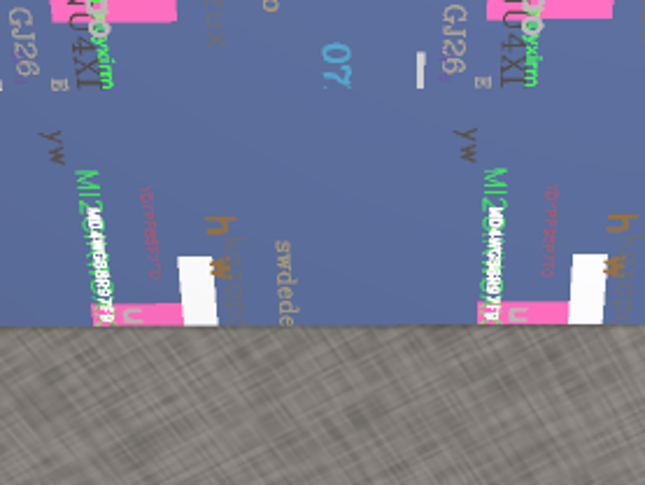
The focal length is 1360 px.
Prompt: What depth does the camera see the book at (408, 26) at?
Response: about 24.8 centimetres

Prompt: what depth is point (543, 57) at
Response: about 24.9 centimetres

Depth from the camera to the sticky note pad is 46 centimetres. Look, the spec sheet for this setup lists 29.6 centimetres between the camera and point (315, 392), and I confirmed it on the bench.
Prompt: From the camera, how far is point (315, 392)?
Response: 29.6 centimetres

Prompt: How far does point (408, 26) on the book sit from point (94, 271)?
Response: about 8 centimetres

